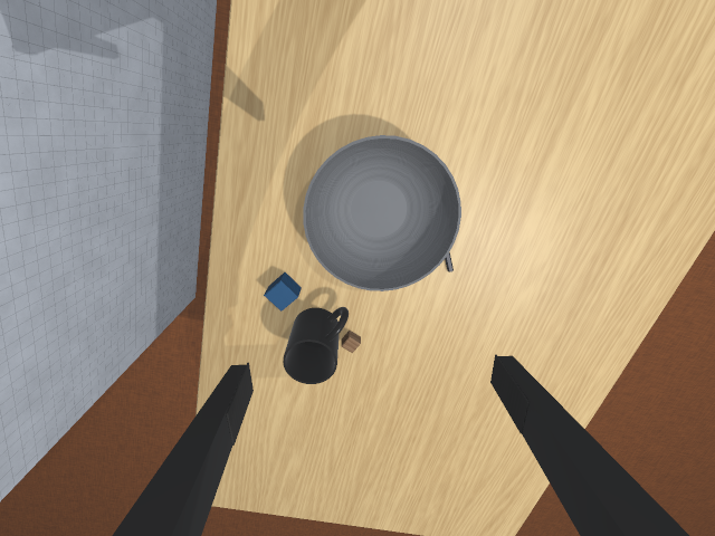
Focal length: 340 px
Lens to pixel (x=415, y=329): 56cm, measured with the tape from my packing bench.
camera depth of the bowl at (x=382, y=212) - 48cm
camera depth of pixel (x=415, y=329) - 56cm
